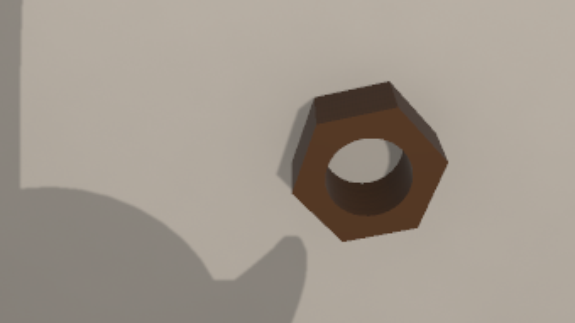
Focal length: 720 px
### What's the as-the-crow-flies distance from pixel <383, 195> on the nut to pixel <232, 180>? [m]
0.047 m.

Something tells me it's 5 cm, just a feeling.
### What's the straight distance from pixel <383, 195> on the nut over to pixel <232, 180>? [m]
0.047 m.

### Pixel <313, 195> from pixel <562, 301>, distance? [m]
0.104 m.

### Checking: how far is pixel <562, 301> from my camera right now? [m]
0.246 m.

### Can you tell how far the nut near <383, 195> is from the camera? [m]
0.216 m.

